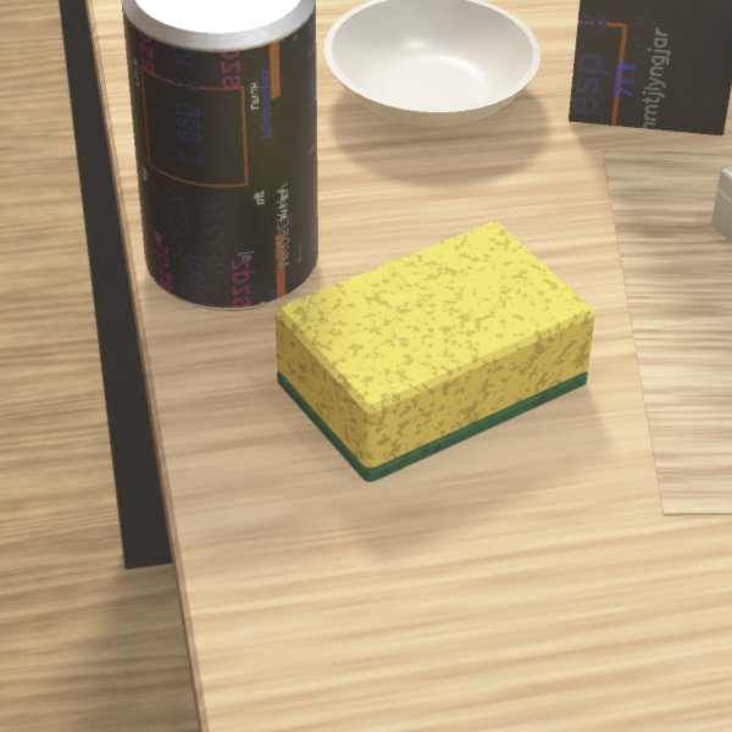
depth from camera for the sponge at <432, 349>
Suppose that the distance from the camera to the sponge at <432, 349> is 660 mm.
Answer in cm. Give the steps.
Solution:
Depth = 66.0 cm (from the question)
No estimate is needed, so the answer is 66.0 cm.
